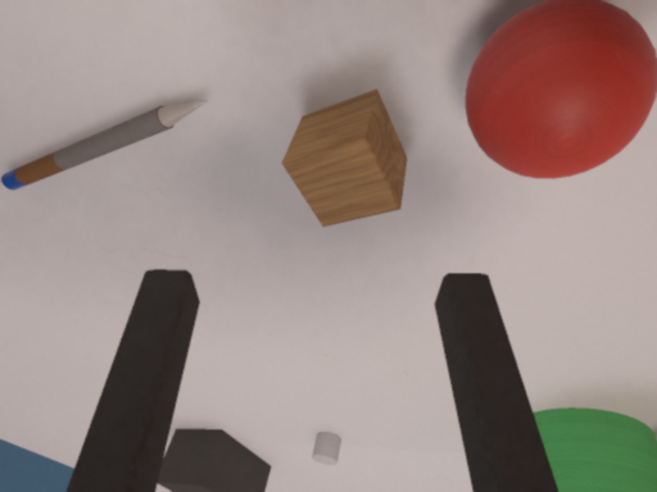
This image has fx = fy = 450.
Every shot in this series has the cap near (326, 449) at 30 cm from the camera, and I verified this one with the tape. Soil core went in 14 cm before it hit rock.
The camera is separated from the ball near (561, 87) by 8 cm.
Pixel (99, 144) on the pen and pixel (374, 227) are 9 cm apart.
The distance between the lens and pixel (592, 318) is 17 cm.
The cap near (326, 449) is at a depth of 30 cm.
